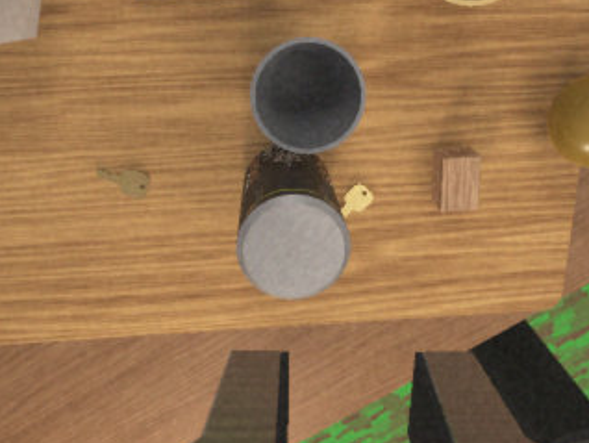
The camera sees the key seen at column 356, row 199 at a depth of 438 mm.
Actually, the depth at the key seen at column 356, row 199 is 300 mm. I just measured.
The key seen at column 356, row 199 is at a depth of 300 mm.
